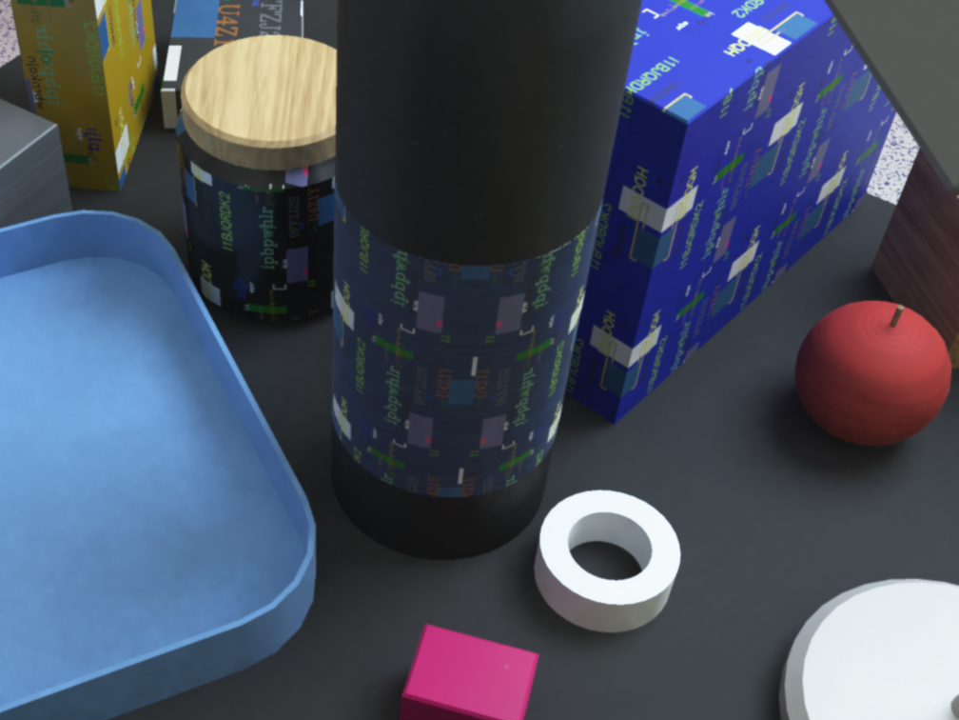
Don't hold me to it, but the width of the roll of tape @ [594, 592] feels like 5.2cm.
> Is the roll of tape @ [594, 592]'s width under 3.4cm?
no
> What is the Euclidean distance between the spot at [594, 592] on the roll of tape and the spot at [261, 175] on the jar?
21.1cm
